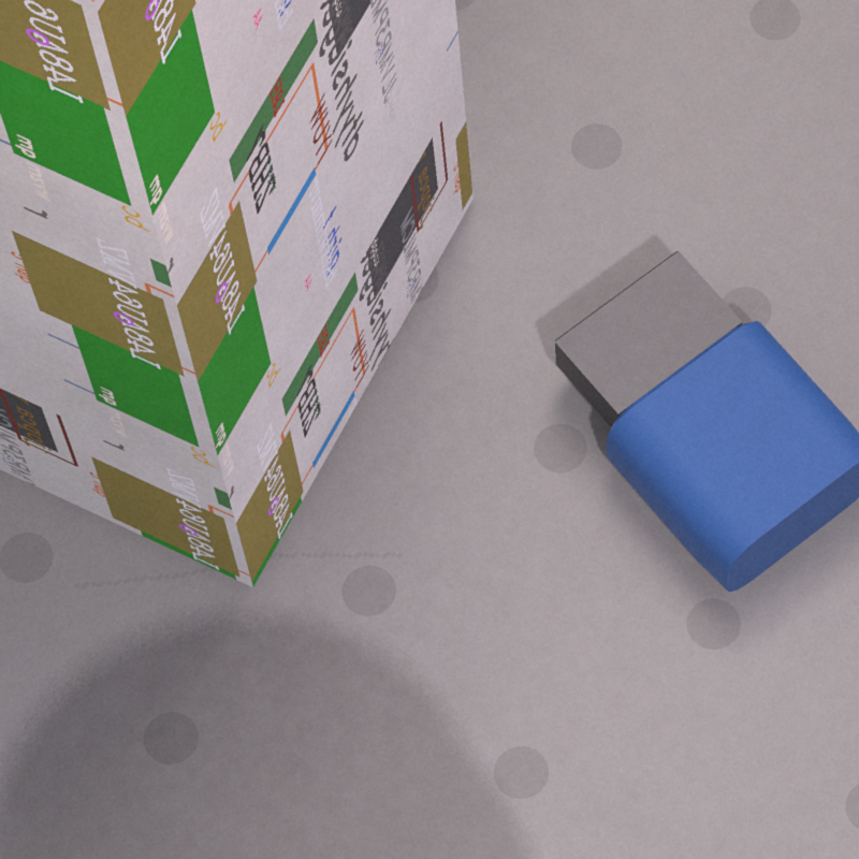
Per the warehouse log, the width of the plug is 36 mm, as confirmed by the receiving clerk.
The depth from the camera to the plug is 651 mm.
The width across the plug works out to 36 mm.
